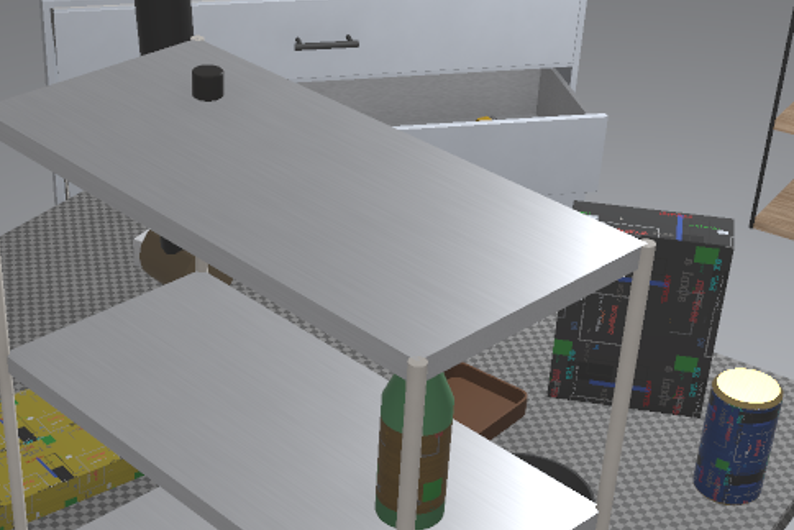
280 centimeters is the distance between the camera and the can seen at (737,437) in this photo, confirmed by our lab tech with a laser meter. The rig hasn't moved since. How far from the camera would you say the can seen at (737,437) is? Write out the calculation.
Distance from the camera = 280.0 cm (your figure)
Answer: 280.0 cm
